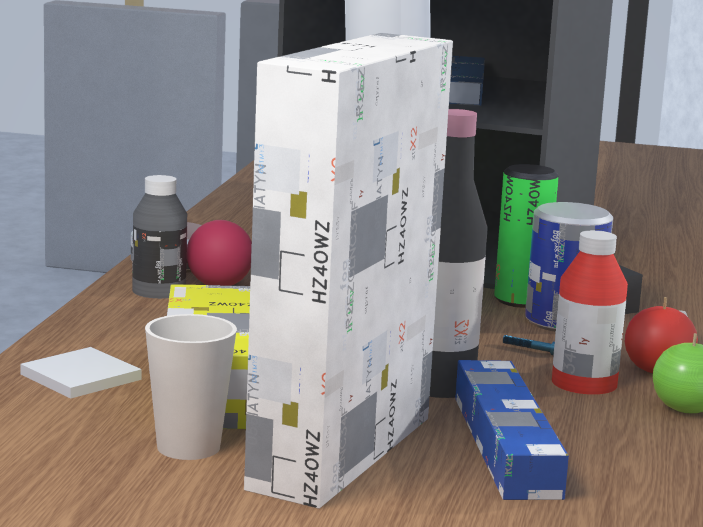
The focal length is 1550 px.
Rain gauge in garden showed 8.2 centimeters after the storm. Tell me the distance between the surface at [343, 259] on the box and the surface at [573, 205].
50 centimeters
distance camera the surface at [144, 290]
149.1 centimeters
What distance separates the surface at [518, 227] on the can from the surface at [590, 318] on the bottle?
23.7 centimeters
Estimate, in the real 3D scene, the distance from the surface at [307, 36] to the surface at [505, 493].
71.8 centimeters
